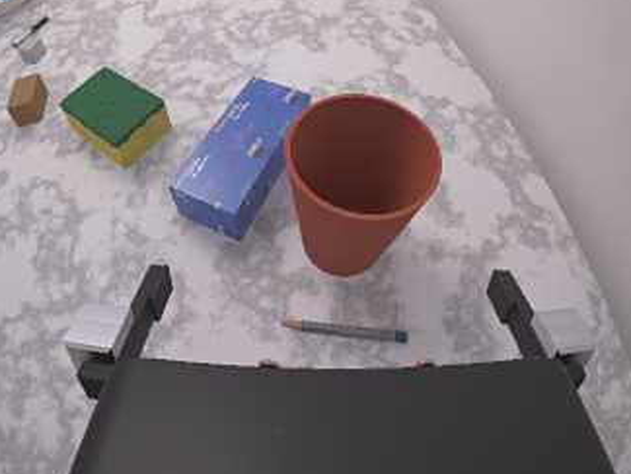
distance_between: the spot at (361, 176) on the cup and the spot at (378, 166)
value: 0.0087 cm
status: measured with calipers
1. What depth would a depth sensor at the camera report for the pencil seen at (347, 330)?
Approximately 28.8 cm
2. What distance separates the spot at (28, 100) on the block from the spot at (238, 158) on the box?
Approximately 24.7 cm
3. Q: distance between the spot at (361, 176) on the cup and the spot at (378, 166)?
I think there's been a mix-up: it looks like 1.9 cm, not 0.0087 cm.
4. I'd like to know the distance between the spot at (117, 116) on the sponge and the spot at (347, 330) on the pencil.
Approximately 25.8 cm
